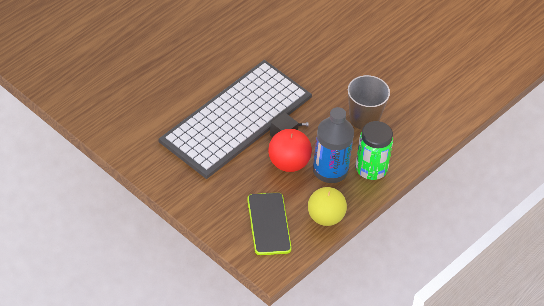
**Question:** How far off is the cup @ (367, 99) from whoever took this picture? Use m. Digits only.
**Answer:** 3.62

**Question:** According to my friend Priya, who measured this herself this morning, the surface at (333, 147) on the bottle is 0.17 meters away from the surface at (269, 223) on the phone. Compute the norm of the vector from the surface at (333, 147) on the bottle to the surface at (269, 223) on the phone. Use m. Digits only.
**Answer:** 0.17

